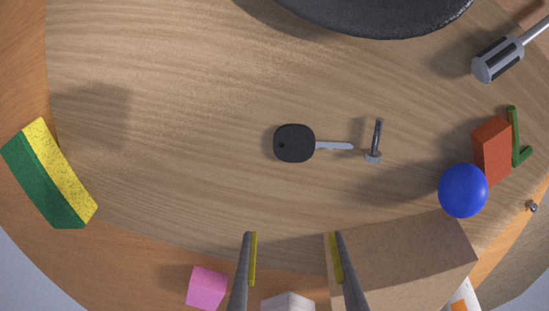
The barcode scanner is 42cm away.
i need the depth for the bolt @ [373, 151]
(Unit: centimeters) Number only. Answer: 15
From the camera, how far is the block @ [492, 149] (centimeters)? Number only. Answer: 13.2
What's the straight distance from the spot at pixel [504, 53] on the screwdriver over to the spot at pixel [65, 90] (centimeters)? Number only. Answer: 31
